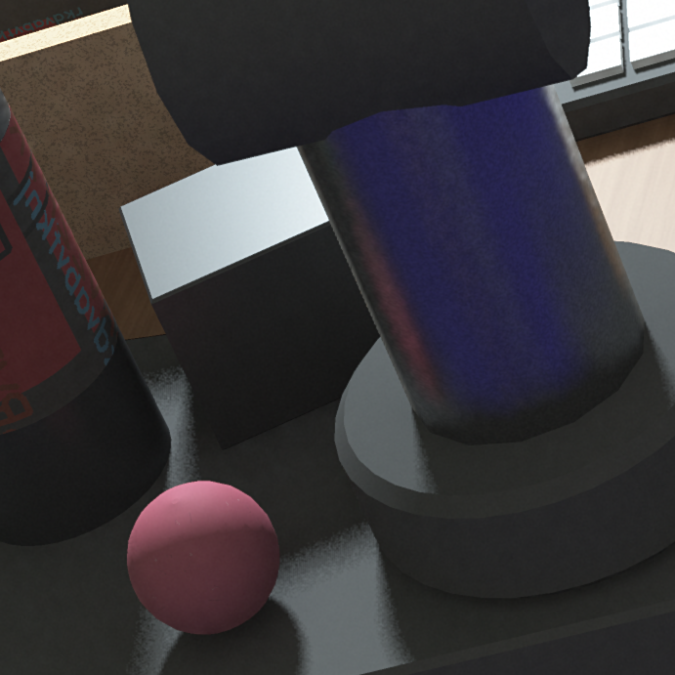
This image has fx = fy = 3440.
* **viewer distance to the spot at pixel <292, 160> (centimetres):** 95.7
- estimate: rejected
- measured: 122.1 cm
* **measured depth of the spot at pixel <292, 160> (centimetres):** 122.1
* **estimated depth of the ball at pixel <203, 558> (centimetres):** 110.7
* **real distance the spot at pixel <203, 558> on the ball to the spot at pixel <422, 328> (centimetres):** 10.8
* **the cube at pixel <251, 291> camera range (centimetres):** 118.8
